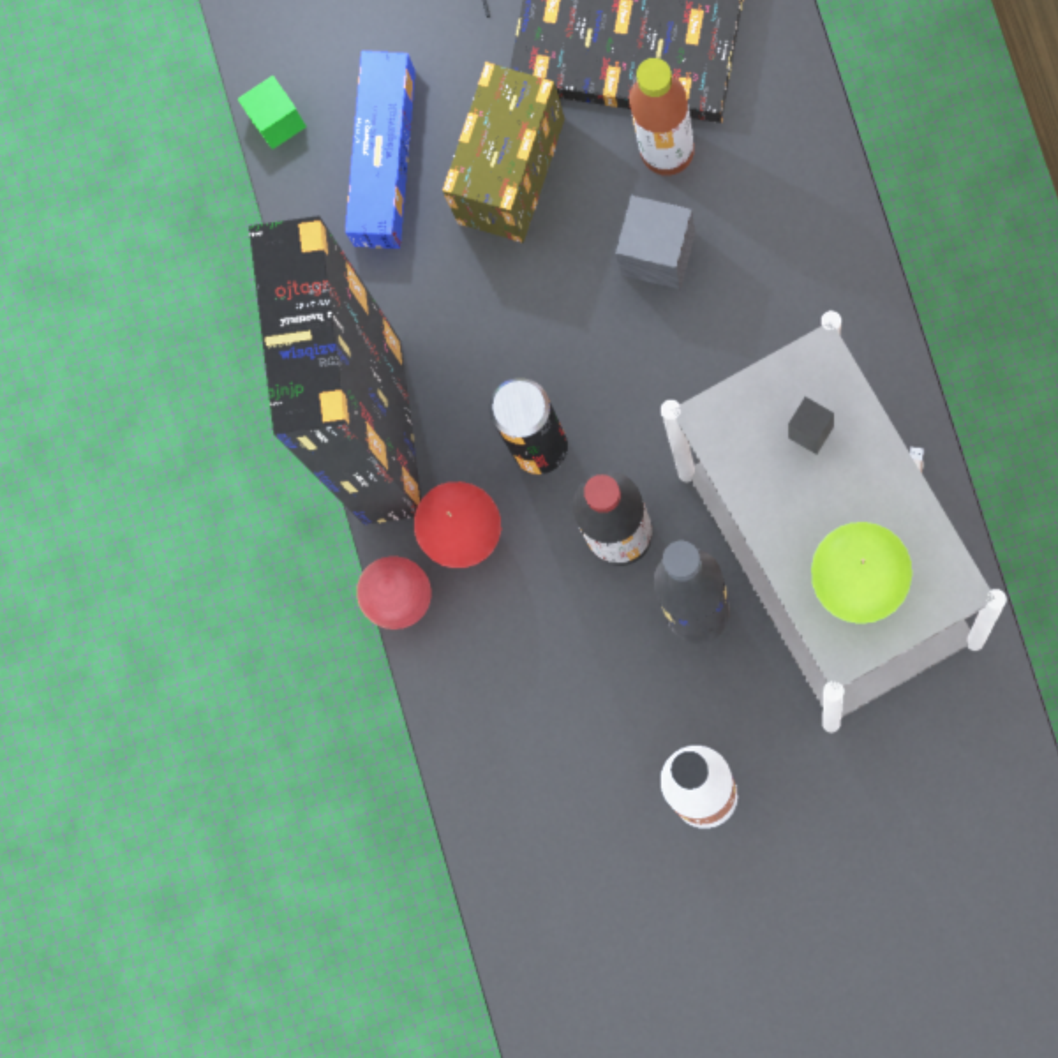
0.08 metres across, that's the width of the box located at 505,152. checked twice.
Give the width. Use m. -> That's given as 0.08 metres.
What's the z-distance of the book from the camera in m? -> Depth: 1.76 metres.
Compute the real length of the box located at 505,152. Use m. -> It's 0.14 metres long.
